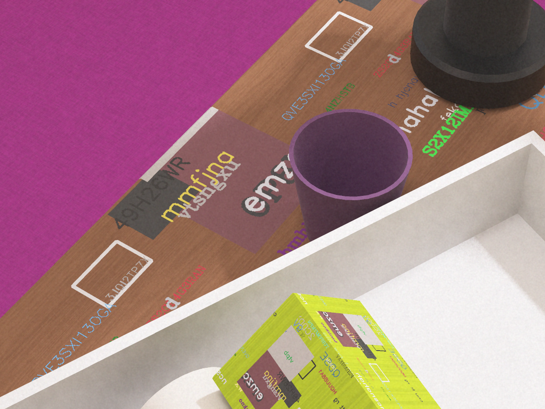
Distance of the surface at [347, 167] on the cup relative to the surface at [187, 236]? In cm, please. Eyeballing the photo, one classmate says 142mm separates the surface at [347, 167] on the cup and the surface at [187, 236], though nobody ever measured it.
about 12 cm
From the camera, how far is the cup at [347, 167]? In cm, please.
about 98.5 cm
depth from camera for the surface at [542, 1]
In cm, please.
about 231.5 cm
